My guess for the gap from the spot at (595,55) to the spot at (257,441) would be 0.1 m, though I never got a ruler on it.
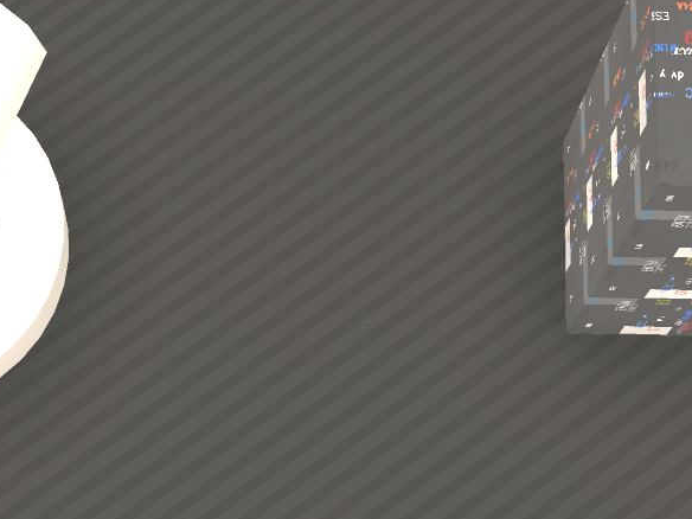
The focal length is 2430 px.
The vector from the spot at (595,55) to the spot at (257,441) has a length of 0.193 m.
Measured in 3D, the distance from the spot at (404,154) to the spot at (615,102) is 0.139 m.
